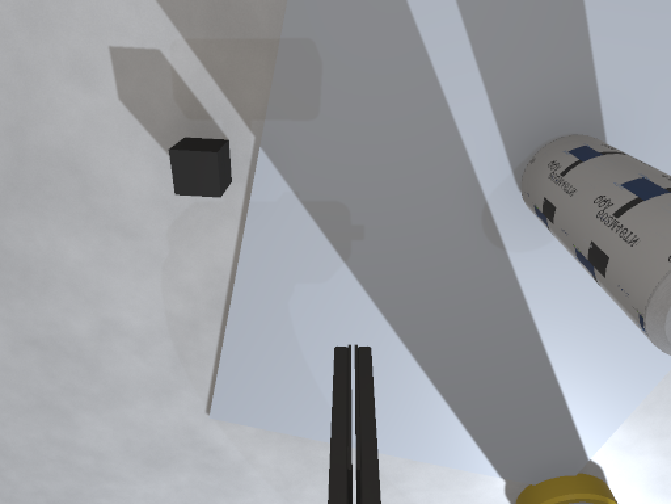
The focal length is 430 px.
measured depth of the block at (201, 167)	23.9 centimeters.
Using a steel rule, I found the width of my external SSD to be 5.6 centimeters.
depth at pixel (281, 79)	23.8 centimeters.
